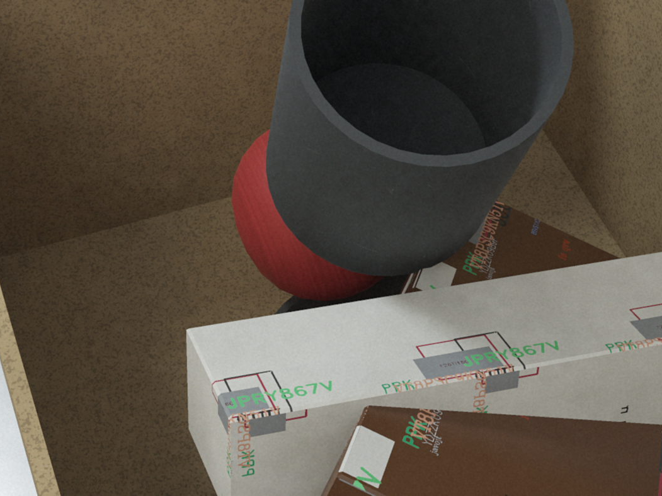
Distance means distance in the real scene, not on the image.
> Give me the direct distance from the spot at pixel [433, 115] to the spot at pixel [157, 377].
168 mm
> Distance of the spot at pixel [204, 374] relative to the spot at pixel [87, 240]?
222 mm
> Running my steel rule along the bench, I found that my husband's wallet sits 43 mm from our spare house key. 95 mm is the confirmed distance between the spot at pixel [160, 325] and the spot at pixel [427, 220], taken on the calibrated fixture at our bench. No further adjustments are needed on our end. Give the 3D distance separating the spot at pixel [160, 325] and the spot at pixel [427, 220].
95 mm
